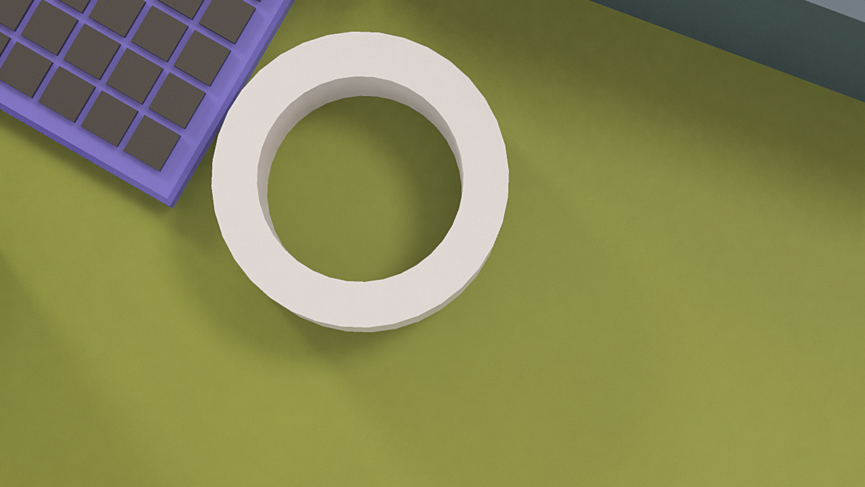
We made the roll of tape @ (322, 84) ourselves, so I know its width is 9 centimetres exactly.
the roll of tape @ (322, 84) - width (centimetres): 9
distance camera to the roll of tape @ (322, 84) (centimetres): 63
